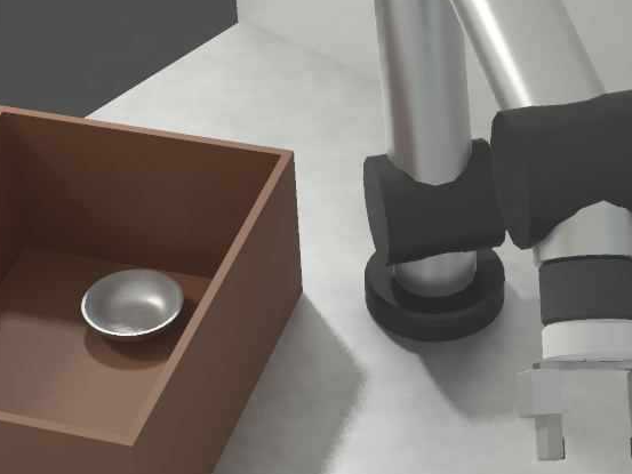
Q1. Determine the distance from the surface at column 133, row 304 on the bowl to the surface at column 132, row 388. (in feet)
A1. 0.4 ft.

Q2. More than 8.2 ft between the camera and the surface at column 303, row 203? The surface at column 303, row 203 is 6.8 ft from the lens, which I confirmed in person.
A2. No.

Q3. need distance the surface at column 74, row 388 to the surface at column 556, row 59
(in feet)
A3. 2 ft.

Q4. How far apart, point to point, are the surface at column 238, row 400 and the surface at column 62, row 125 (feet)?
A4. 1.1 ft.

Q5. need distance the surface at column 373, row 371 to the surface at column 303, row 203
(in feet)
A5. 0.9 ft.

